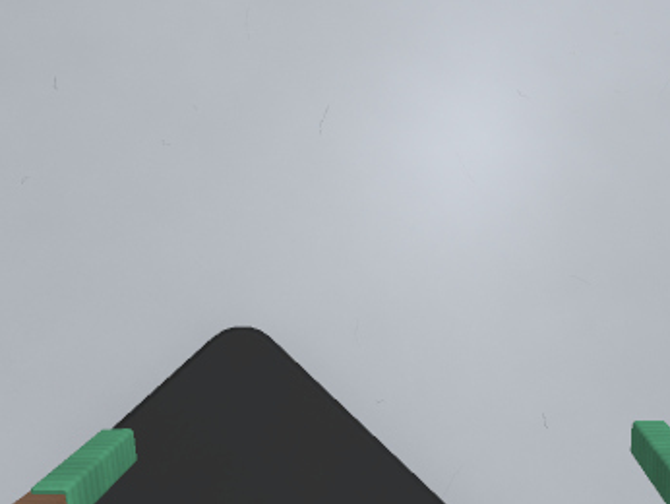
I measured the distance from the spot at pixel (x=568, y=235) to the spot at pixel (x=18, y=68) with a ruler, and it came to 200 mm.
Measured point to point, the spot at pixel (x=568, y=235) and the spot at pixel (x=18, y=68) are 200 mm apart.
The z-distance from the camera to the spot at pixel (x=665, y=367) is 182 mm.
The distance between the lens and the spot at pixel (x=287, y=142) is 201 mm.
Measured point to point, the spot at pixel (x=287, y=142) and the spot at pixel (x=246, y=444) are 103 mm apart.
